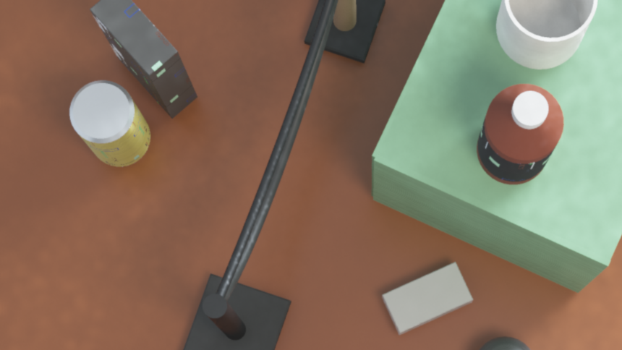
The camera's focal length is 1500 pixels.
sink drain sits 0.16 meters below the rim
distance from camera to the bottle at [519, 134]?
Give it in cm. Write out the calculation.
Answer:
Physical size ≈ 6.7 cm
Edges: (485, 117), (553, 151)
Size in pixels = √((553 − 485)² + (151 − 117)²) = 76 px
Distance = focal length × physical size ÷ size in pixels = 1500 × 6.7 ÷ 76 = 132.2 cm
